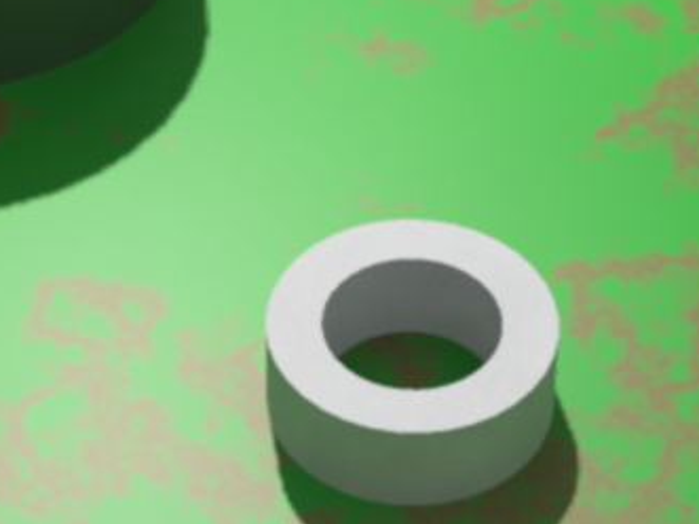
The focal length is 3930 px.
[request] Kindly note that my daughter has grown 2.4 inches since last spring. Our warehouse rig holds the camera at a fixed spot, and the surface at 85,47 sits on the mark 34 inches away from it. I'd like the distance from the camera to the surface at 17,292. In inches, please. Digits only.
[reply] 32.1
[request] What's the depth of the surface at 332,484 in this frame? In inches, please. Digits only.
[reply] 30.6
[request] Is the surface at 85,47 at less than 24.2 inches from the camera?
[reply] No
